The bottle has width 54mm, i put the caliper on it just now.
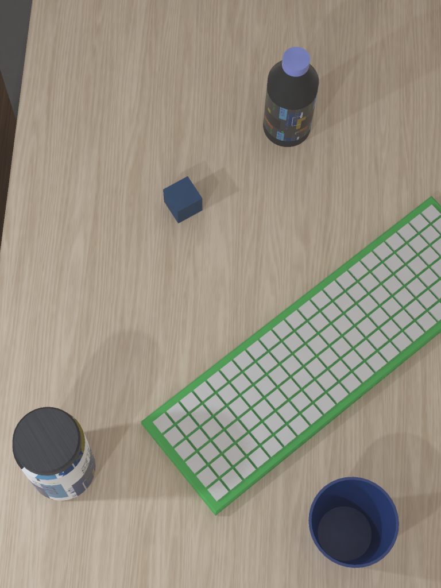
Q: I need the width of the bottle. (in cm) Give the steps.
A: True size ≈ 5.4 cm (given)
No estimate is needed, so the answer is 5.4 cm.
